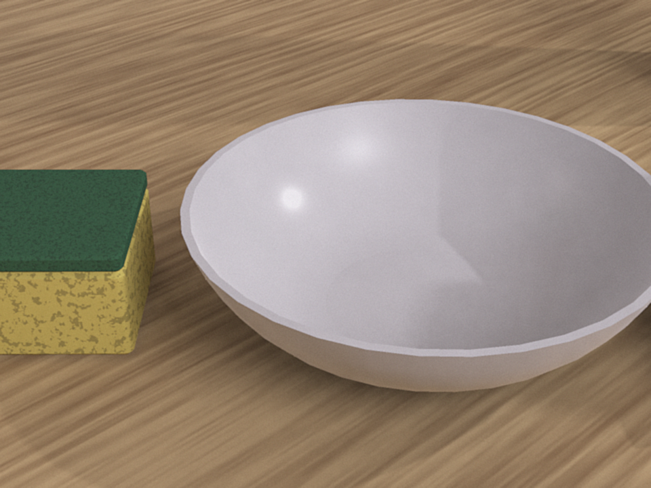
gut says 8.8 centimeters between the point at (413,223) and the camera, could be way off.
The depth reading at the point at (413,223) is 39.6 centimeters.
